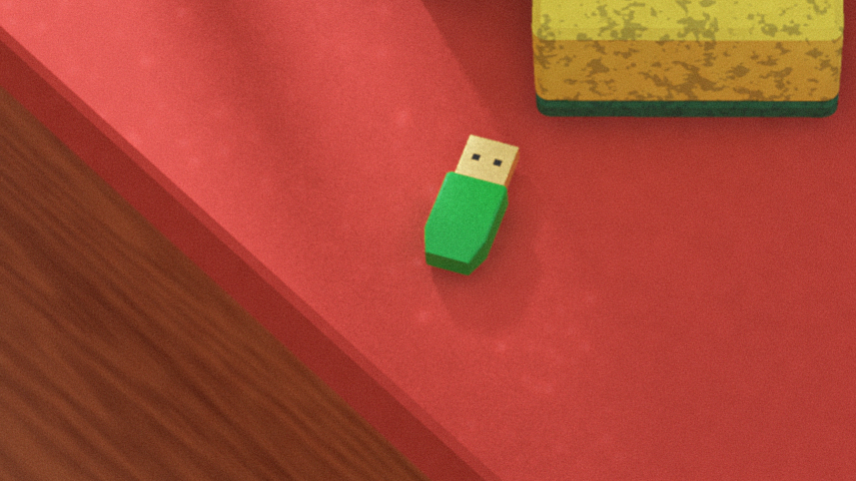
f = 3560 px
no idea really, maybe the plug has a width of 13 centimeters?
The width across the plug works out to 1.6 centimeters.
